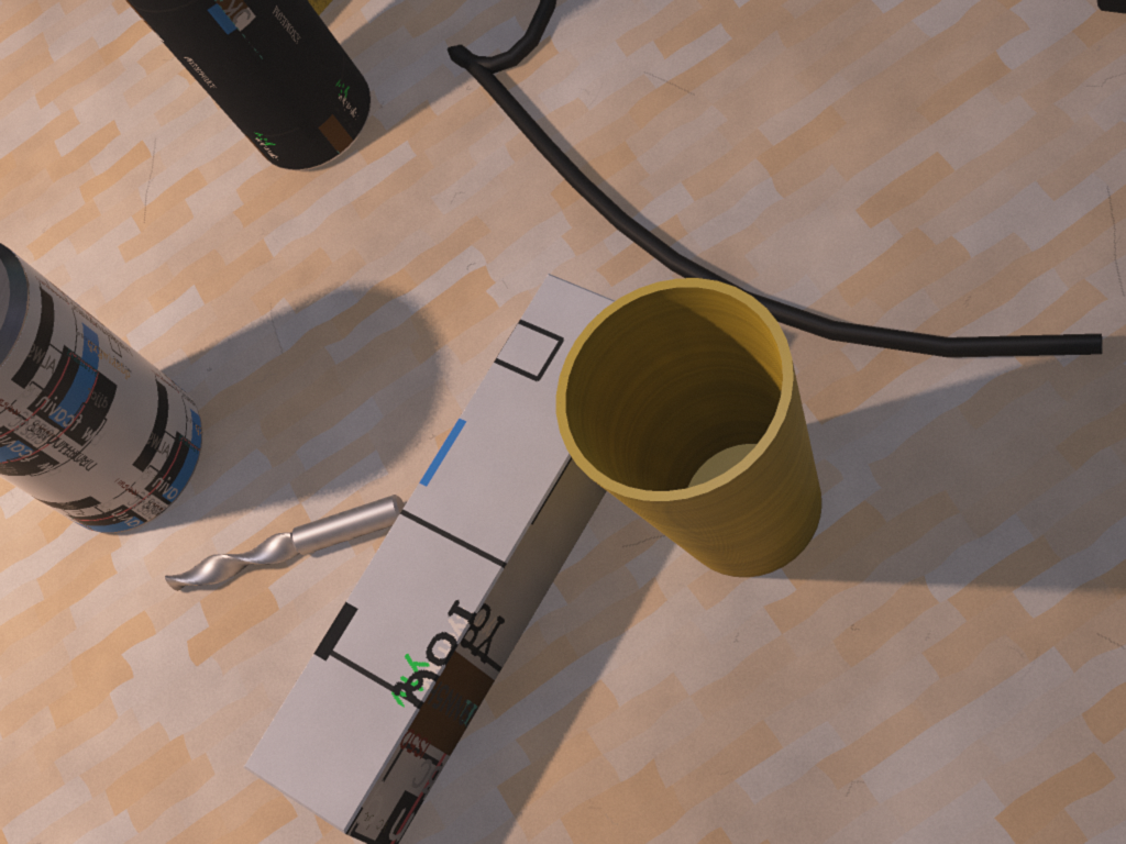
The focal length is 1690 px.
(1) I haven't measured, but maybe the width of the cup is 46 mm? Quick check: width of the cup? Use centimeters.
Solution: I'd put it at 6.8 cm.
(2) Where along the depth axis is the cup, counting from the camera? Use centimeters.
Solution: Roughly 55.9 cm from the viewpoint.
